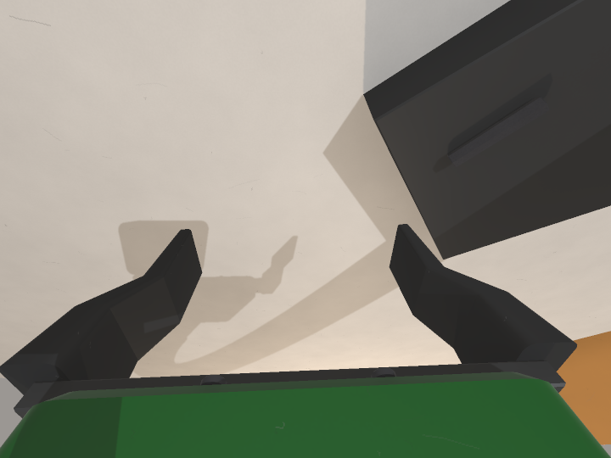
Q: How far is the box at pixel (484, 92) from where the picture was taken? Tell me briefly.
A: Close to 109 mm.
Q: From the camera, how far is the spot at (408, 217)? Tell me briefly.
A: Depth: 206 mm.
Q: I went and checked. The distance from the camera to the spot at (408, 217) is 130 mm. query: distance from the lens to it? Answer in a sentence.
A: That's 130 mm.
